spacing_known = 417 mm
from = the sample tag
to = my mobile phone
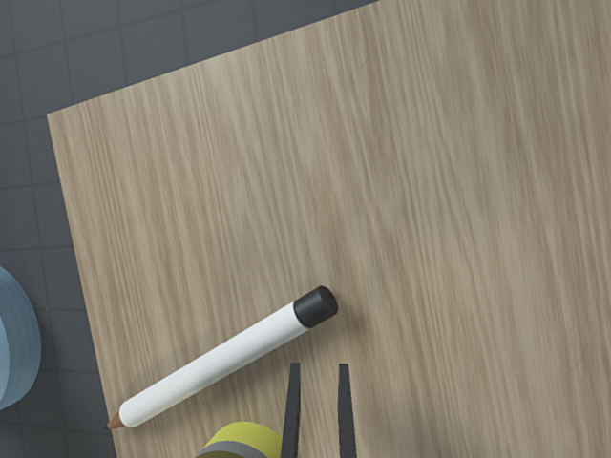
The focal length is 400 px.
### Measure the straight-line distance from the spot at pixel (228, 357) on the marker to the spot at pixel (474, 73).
148 mm

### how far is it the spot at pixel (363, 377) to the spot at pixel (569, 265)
89 mm

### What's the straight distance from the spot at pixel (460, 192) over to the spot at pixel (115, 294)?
170 mm

